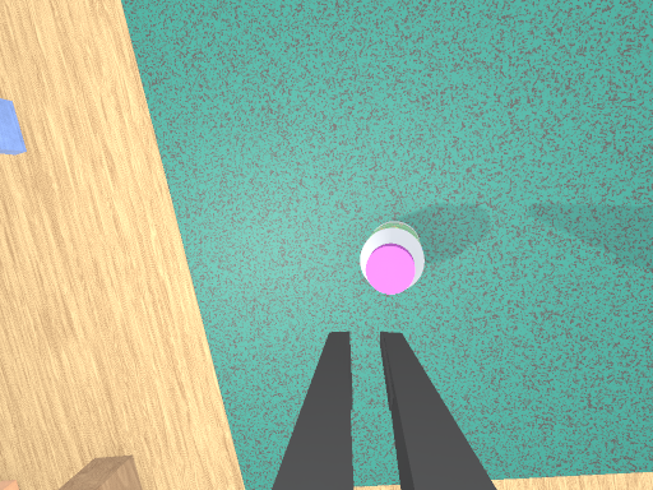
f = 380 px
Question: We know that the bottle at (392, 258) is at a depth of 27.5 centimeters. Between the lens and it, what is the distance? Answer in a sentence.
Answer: That's 27.5 centimeters.

